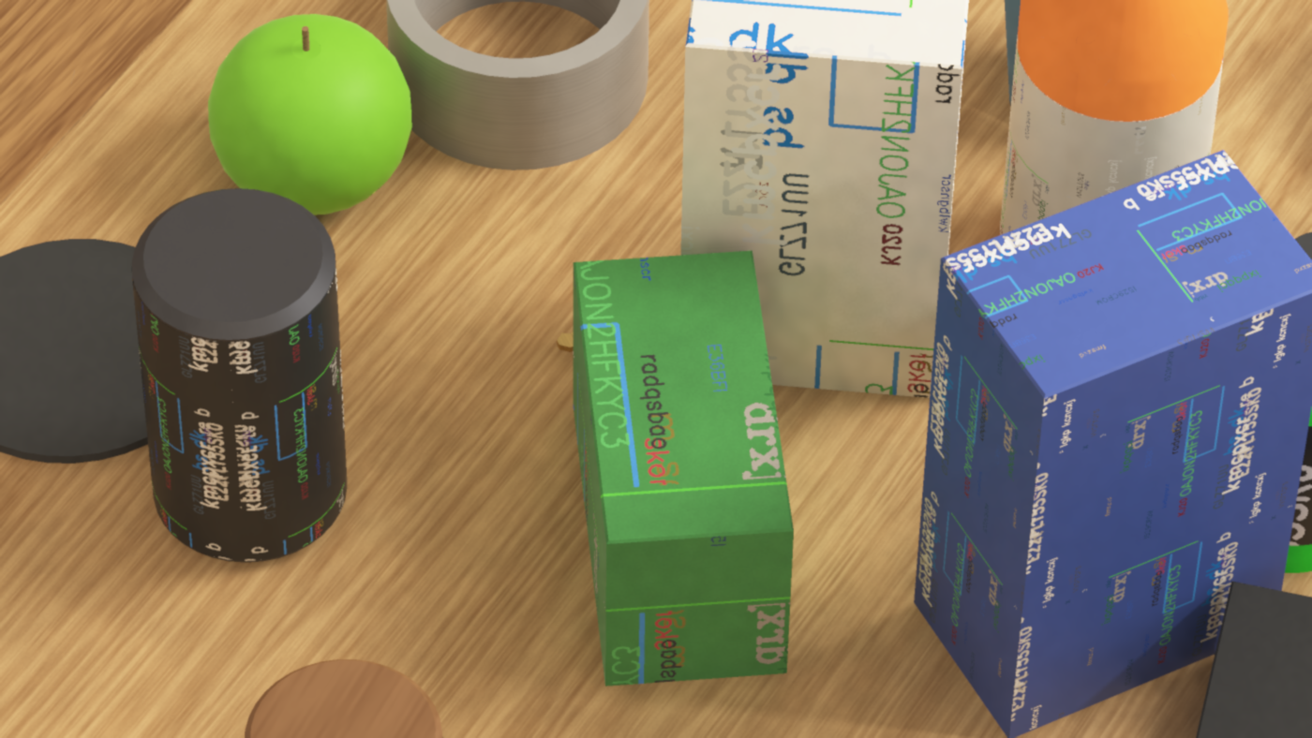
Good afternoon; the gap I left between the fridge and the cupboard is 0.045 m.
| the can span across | 0.07 m |
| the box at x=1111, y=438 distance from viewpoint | 1.64 m |
